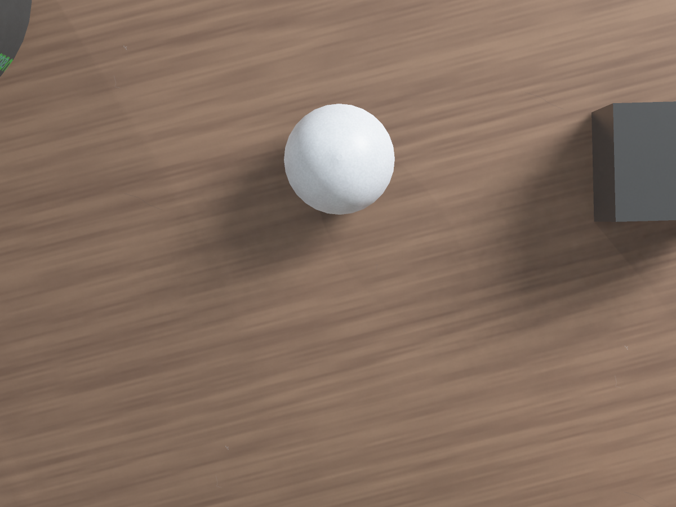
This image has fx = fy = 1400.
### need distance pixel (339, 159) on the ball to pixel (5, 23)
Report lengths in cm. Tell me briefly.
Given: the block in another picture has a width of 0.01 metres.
My estimate is 12.5 centimetres.

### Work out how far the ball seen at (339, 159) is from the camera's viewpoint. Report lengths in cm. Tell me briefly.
48.4 centimetres, roughly.

